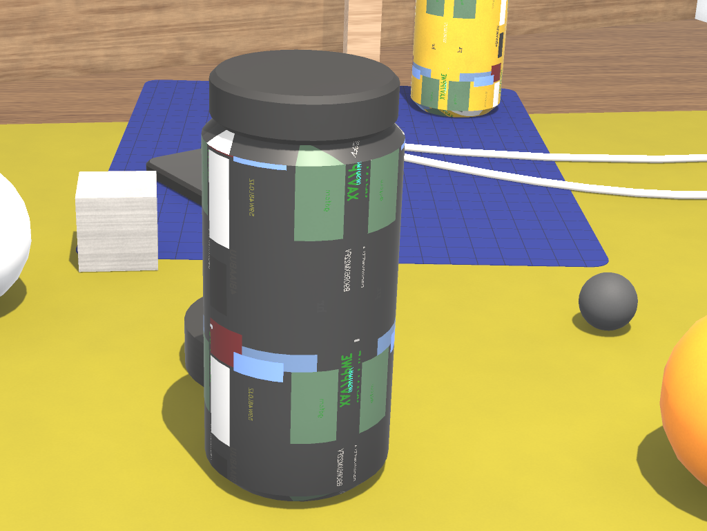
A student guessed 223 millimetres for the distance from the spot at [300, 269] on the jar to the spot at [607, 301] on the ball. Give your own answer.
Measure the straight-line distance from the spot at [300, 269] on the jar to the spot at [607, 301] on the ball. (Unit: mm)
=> 199 millimetres
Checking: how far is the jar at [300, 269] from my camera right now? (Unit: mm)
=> 394 millimetres
